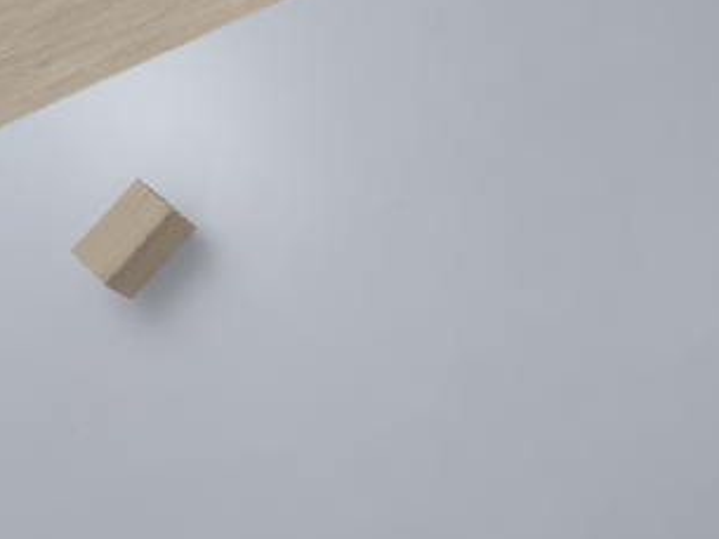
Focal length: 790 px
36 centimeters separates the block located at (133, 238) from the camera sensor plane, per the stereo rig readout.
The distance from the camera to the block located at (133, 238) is 36 centimeters.
